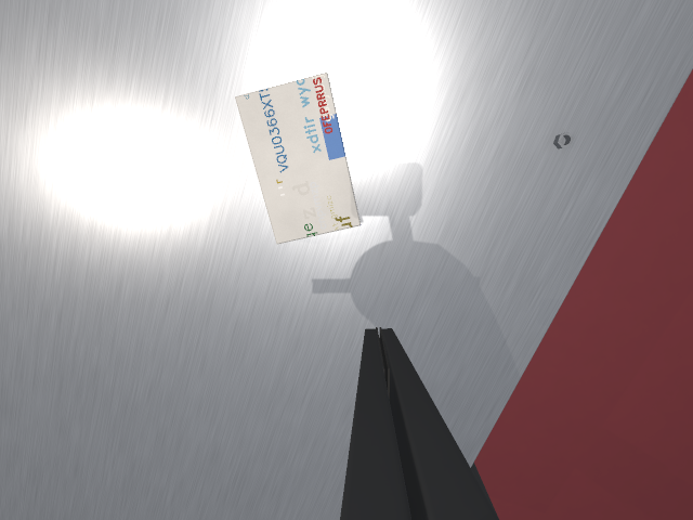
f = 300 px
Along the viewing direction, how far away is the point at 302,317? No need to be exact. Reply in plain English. Around 10 inches.
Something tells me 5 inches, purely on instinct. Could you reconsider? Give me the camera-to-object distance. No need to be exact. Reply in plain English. I'd say 10 inches.
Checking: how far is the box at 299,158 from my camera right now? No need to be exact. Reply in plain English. I'd say 8 inches.
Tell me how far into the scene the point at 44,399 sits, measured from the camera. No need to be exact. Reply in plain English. Roughly 11 inches.
